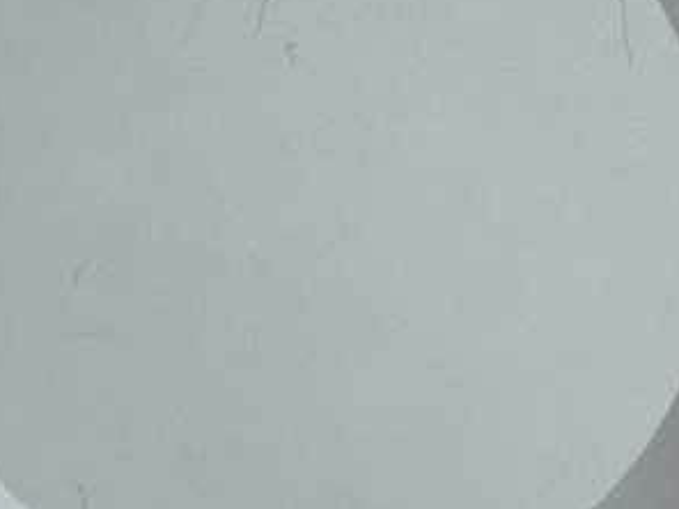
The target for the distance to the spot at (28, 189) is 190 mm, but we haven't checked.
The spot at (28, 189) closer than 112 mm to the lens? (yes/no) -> No
